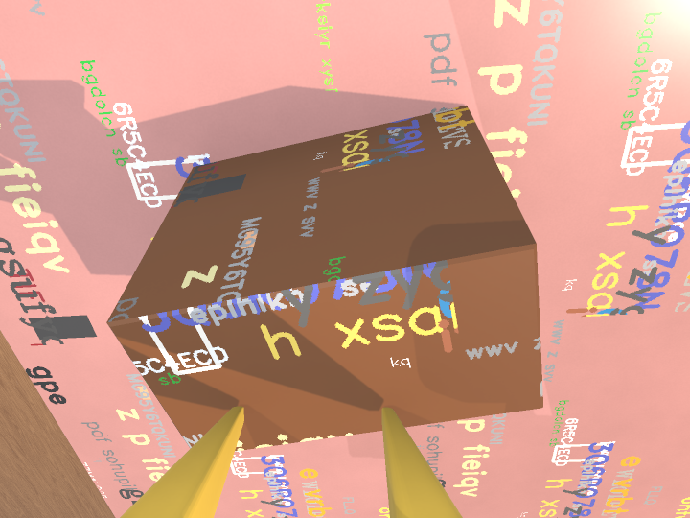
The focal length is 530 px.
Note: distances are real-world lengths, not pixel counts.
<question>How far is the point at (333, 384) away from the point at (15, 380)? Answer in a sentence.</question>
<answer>The straight-line distance between the point at (333, 384) and the point at (15, 380) is 56in.</answer>
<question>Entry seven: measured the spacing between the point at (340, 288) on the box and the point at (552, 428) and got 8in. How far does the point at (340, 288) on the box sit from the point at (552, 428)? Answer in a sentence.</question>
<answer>Going straight from the point at (340, 288) on the box to the point at (552, 428) covers 8in.</answer>
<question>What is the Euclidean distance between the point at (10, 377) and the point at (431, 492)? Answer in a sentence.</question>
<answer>As the crow flies, the point at (10, 377) to the point at (431, 492) is 56in.</answer>
